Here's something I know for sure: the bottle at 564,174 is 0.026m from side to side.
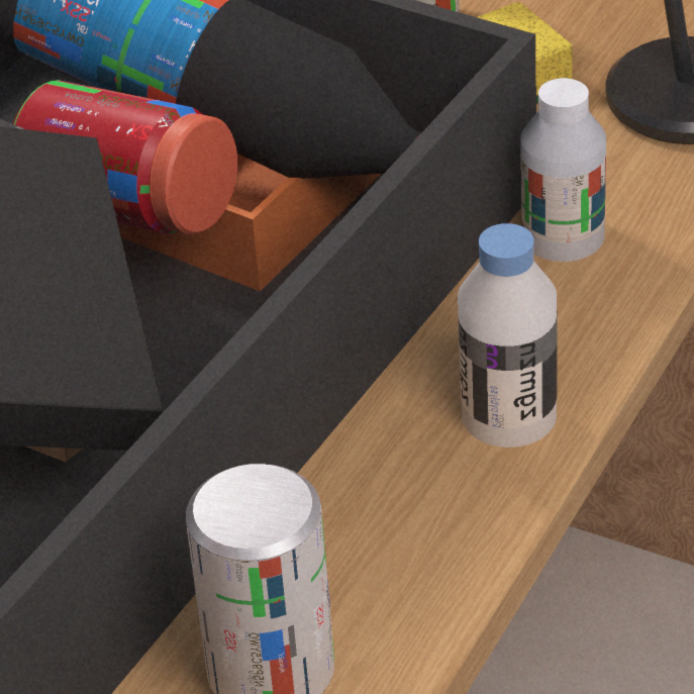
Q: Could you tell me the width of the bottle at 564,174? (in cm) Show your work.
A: Actual span ≈ 2.6 cm (given)
There's nothing to calculate: the width is 2.6 cm.
